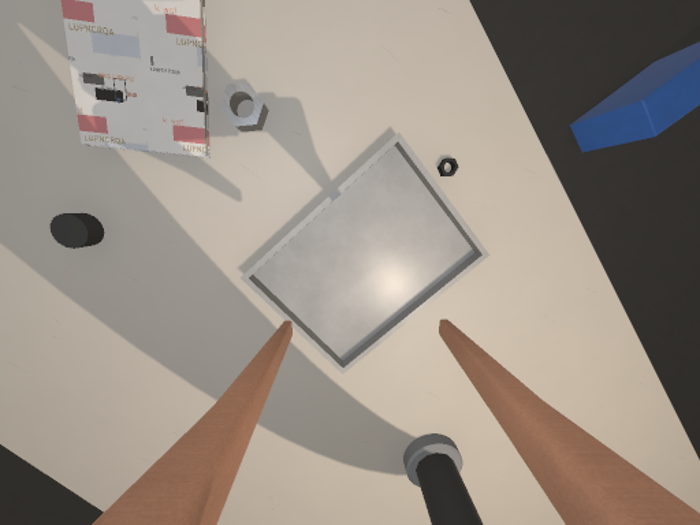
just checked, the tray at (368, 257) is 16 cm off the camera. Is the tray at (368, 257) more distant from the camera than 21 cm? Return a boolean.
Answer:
False
